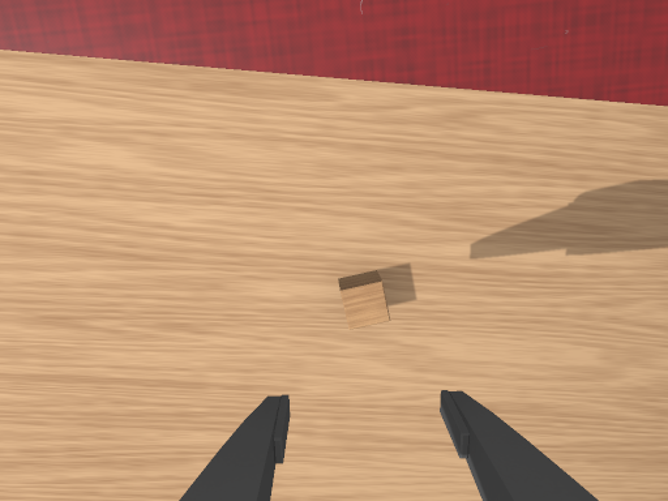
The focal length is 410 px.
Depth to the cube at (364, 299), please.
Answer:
Depth: 8.6 in.
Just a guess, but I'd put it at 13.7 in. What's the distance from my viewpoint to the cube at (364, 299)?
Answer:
8.6 in.
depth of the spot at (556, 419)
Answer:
Estimated at 10.5 in.
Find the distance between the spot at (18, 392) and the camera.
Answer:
About 9.7 in.
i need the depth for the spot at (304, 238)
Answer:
9.2 in, roughly.
